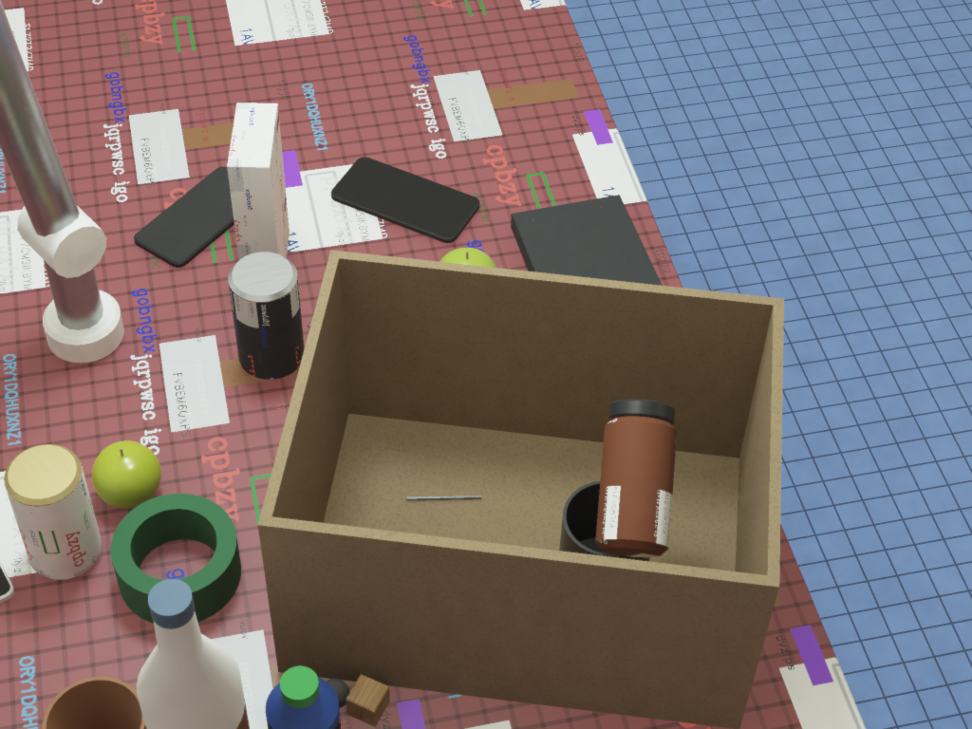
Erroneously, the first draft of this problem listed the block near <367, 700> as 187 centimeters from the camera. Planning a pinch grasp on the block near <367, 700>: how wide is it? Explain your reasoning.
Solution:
Depth ≈ 141.5 cm
Endpoints: (350, 692), (384, 707)
Size in pixels = √((384 - 350)² + (707 - 692)²) = 37 px
Focal length ≈ 1680 px
Real size = depth · size in pixels / focal length = 141.5 · 37 / 1680 = 3.1 cm
